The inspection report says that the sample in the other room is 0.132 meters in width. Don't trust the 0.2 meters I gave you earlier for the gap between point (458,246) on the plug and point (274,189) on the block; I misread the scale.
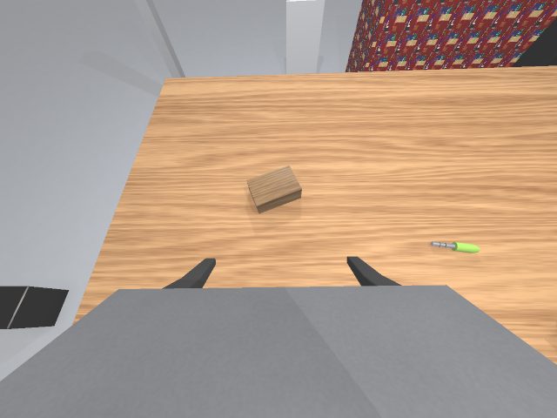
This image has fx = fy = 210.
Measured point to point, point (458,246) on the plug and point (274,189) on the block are 0.269 meters apart.
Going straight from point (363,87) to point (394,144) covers 0.165 meters.
